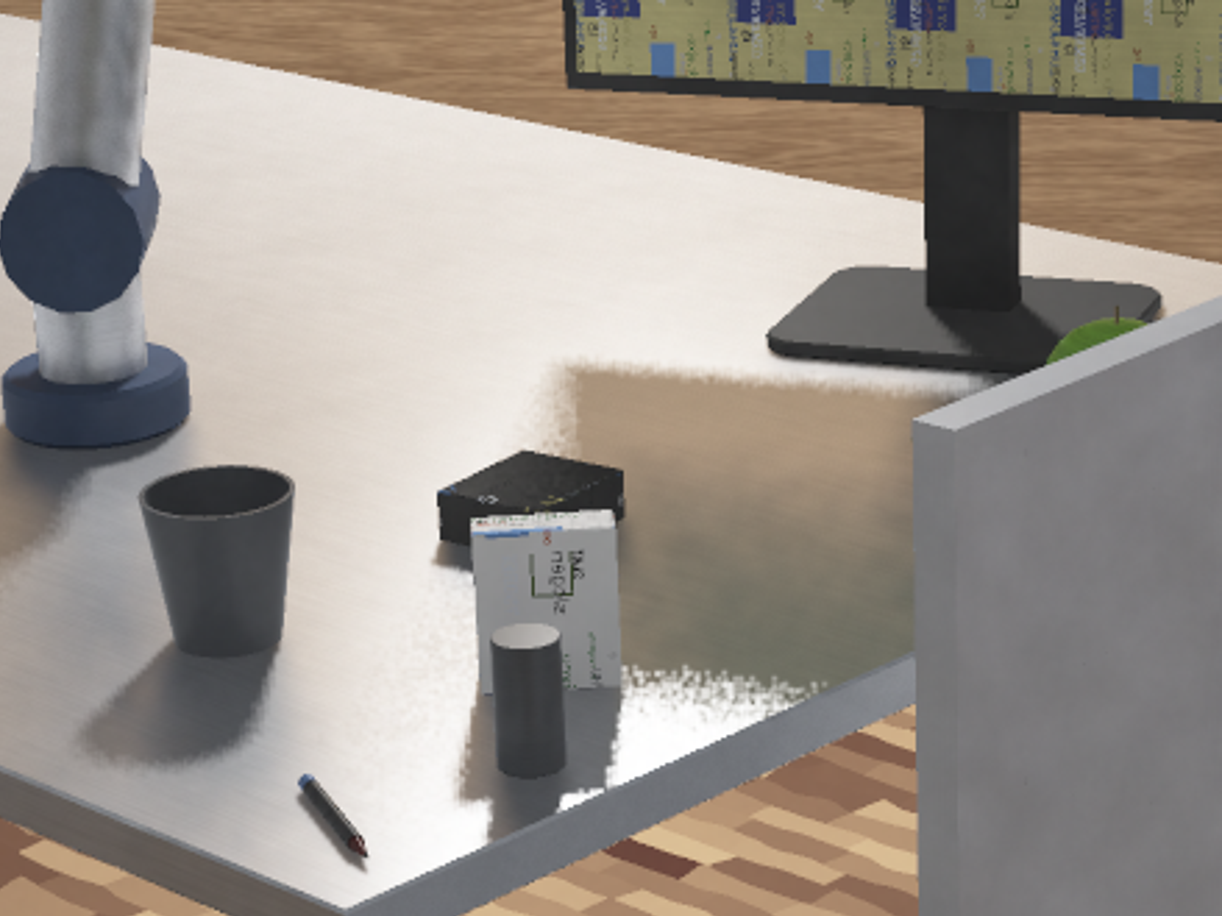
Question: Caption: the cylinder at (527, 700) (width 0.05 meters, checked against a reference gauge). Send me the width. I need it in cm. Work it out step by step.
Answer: Actual size = 5.0 cm (from the question)
There's nothing to calculate: the width is 5.0 cm.
